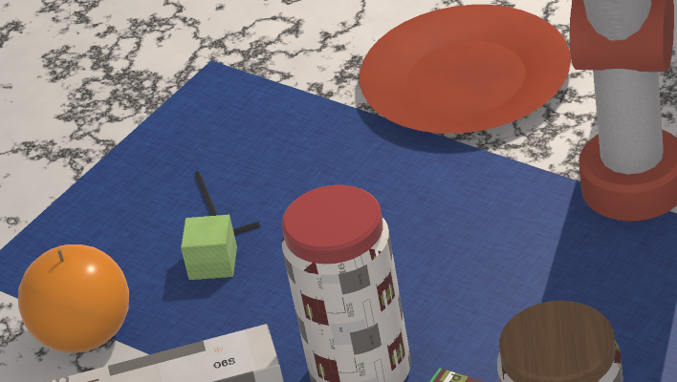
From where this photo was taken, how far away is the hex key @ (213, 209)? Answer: 166 centimeters
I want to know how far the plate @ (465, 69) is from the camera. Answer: 175 centimeters
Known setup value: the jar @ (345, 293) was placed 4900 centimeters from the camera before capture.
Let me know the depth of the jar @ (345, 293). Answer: 4900 centimeters can't be right. It looks like about 141 centimeters.
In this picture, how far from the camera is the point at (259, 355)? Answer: 147 centimeters
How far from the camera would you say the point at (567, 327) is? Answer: 134 centimeters
